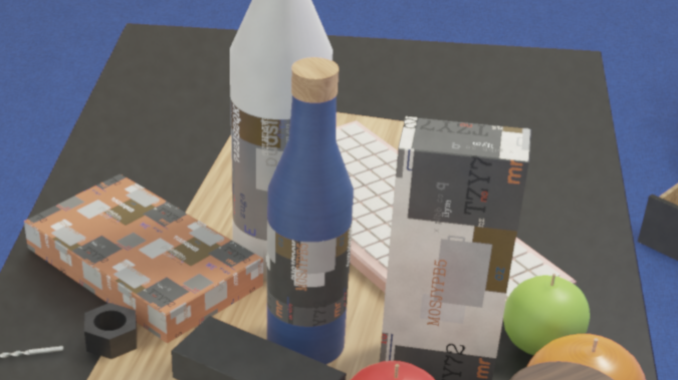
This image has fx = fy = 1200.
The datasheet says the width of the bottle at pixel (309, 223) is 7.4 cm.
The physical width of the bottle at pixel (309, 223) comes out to 7.4 cm.
